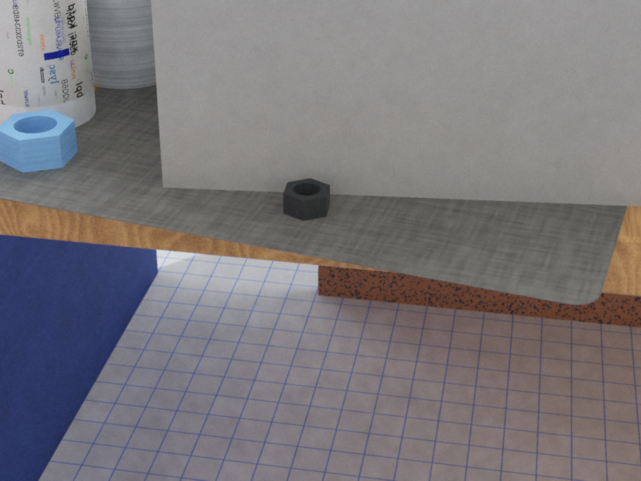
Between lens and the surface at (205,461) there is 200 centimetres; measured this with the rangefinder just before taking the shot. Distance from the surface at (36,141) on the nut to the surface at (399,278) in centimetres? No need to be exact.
174 centimetres
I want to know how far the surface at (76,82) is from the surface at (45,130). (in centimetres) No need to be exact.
4 centimetres
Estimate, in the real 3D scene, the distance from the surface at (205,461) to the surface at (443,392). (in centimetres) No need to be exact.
45 centimetres
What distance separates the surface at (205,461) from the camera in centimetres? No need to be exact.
200 centimetres
